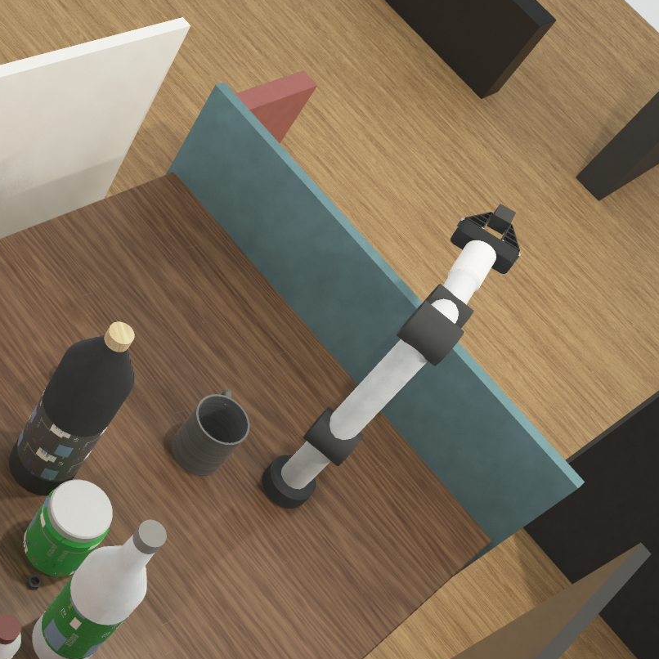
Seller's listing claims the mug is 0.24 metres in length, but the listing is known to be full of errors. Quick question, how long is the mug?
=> About 0.12 metres, I think.
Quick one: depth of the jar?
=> Maybe 1.29 metres.
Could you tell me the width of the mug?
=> Roughly 0.08 metres.
